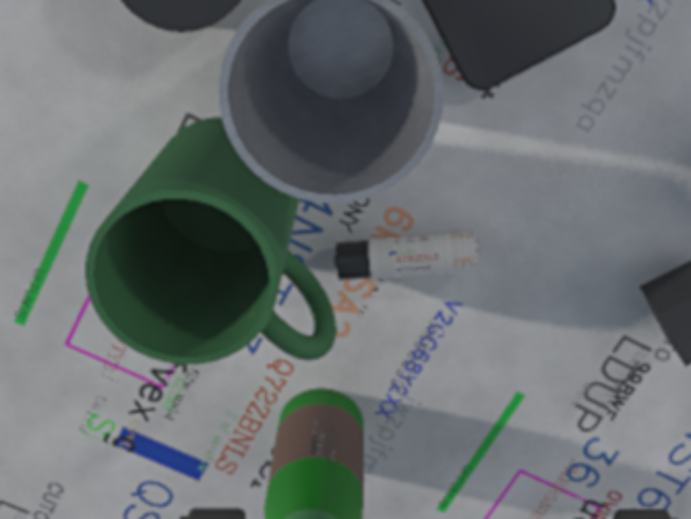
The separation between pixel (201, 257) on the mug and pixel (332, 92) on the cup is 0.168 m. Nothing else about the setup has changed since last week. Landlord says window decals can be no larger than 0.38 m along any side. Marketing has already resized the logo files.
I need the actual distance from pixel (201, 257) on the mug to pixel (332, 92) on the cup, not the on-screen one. 0.168 m
